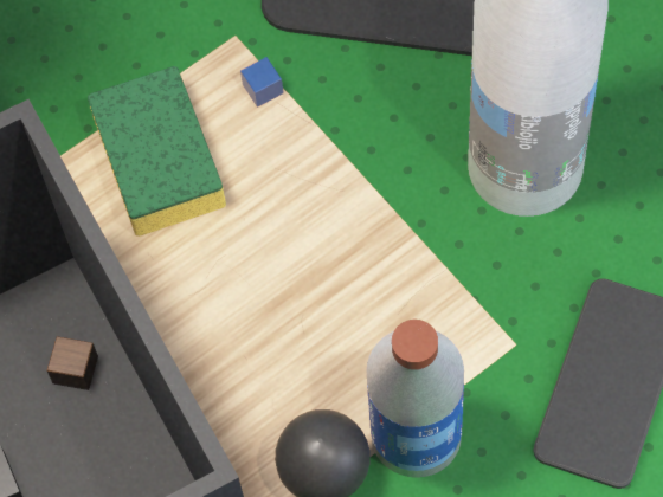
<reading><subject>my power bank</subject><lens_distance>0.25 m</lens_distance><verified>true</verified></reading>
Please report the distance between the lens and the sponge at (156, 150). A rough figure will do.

1.5 m

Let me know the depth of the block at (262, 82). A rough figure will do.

1.5 m

